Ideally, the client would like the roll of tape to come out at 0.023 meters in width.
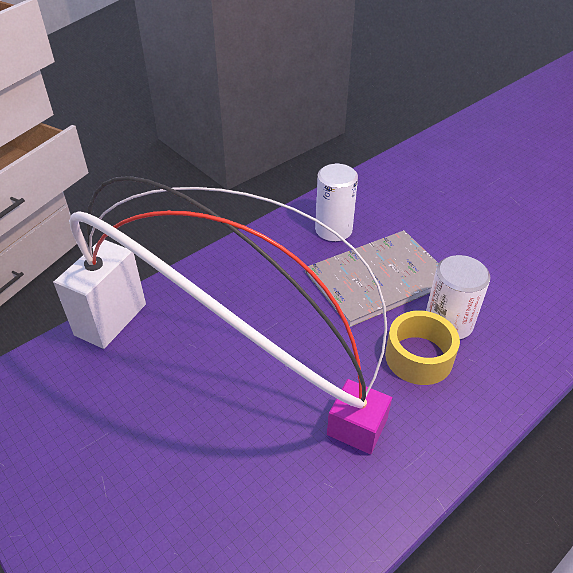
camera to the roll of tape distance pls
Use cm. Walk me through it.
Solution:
True span ≈ 9.3 cm
Opposite edges: (388, 336), (454, 358)
Span in the image = √((454 − 388)² + (358 − 336)²) = 70 px
Focal length ≈ 600 px
Distance from the camera = focal length × true span ÷ span in the image = 600 × 9.3 ÷ 70 = 79.7 cm
